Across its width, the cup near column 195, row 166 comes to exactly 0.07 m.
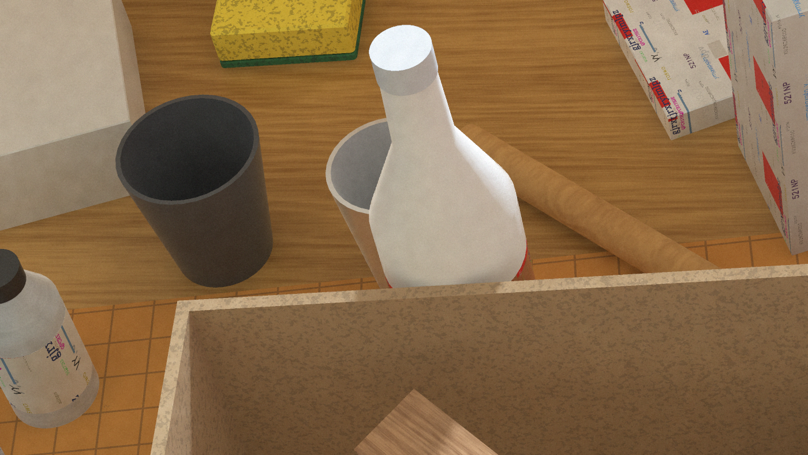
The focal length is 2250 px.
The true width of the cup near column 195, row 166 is 0.07 m.
